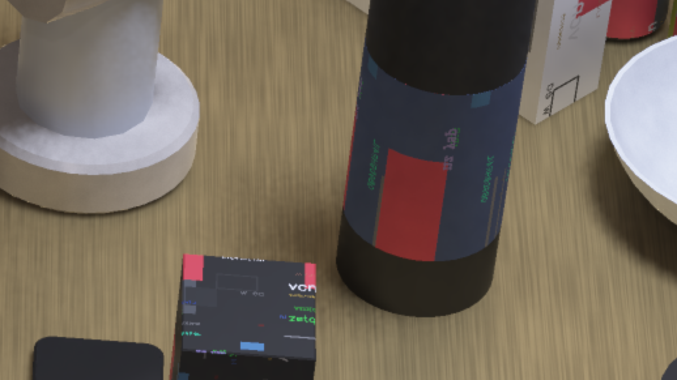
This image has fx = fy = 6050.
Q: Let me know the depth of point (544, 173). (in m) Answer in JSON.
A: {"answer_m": 3.4}
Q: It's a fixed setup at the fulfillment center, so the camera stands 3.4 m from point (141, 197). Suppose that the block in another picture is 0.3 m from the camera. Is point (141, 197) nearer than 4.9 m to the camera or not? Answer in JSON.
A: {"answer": true}
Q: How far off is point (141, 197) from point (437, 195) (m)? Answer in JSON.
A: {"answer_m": 0.2}
